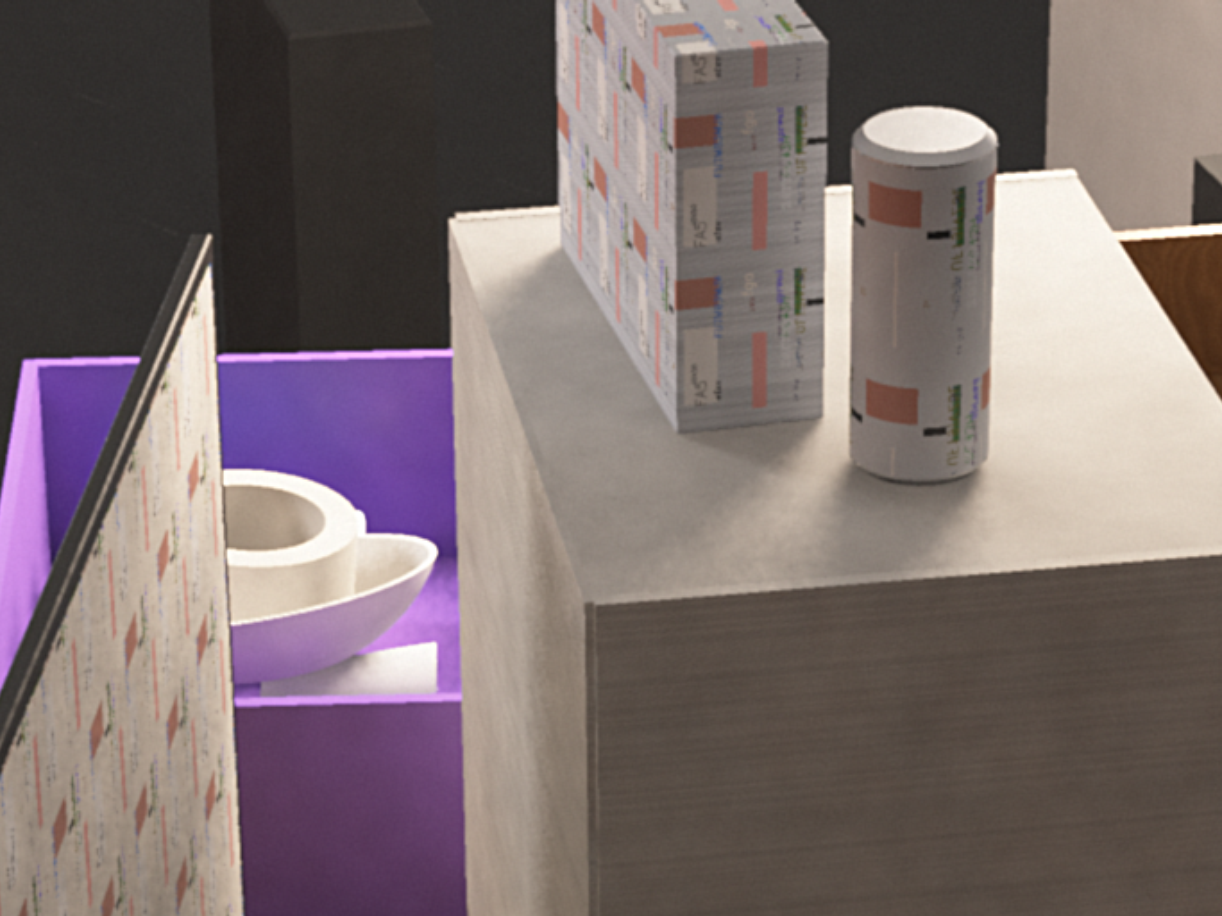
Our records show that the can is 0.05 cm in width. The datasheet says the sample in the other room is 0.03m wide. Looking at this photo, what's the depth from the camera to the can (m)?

Approx. 1.93m.

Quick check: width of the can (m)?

About 0.05m, going by the photo. Is 0.05 cm a typo?

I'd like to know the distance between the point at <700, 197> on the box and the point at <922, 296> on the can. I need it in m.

Approx. 0.1m.

